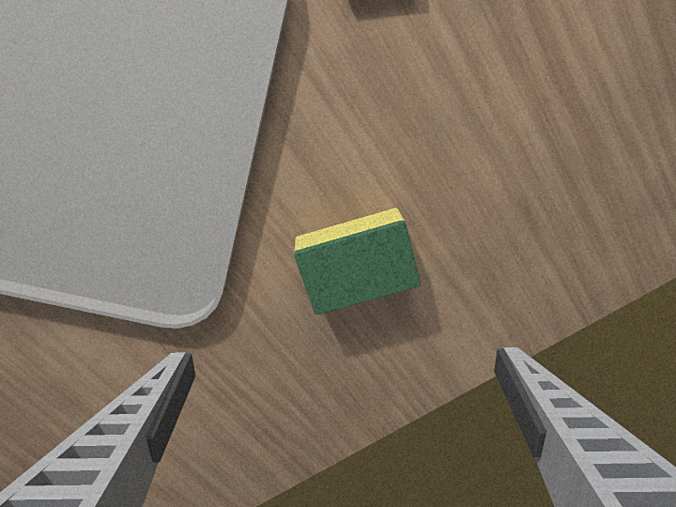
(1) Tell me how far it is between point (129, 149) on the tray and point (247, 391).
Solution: 246 millimeters
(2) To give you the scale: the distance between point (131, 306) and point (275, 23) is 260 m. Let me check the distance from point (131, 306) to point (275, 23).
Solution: That 260 m doesn't fit this picture. I'd estimate 262 millimeters.
